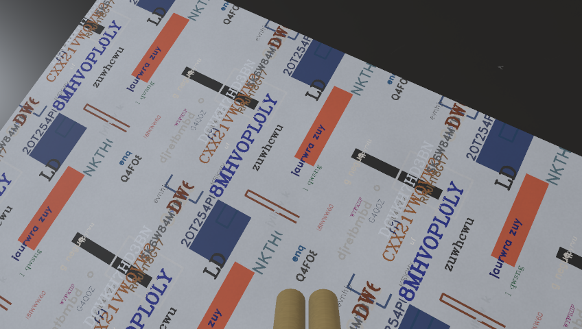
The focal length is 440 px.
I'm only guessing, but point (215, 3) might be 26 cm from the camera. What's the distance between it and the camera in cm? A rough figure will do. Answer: 21 cm
